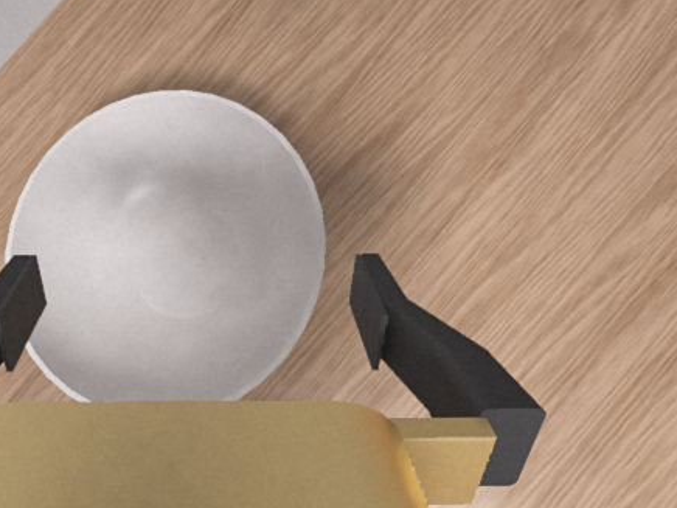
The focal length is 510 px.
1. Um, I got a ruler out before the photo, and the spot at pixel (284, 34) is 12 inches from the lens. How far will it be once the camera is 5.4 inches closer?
6.6 inches
